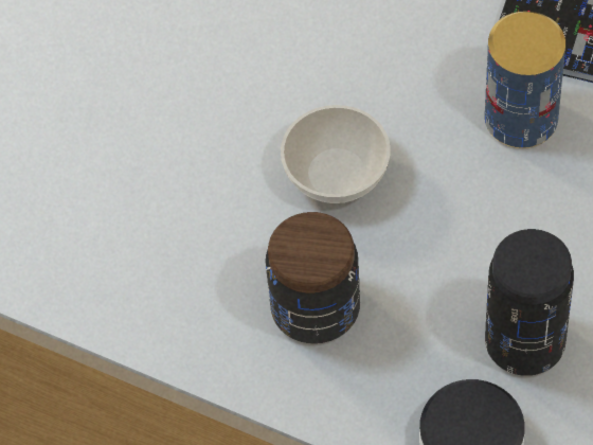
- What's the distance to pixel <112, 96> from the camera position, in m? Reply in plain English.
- Looks like 1.99 m.
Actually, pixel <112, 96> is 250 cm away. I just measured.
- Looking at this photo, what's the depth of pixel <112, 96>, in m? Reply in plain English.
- You said it's 2.5 m.
